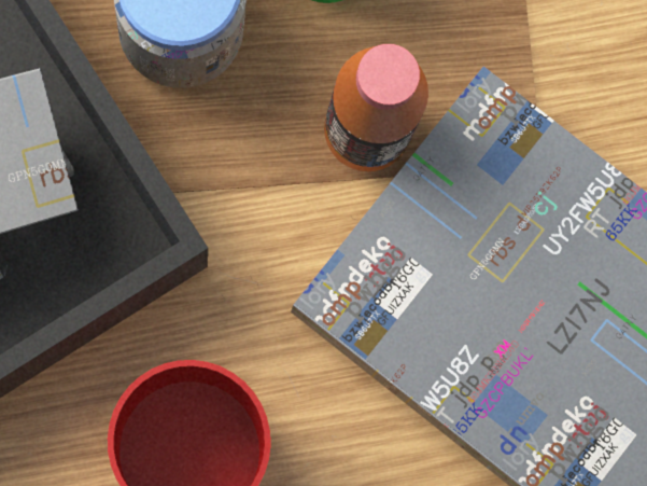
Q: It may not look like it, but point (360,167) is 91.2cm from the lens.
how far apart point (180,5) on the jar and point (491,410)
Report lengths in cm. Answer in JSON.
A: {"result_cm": 19.4}
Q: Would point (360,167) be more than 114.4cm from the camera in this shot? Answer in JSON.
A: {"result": false}
